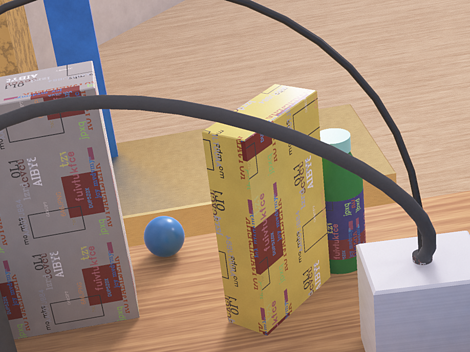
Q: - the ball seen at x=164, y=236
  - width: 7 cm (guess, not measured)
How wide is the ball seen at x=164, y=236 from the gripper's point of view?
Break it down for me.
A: Depth ≈ 88.5 cm
Edge pixels: (144, 236), (184, 236)
Size in the image = 184 − 144 = 40 px
Focal length ≈ 940 px
Physical size = depth × size in the image / focal length = 88.5 × 40 / 940 = 3.8 cm
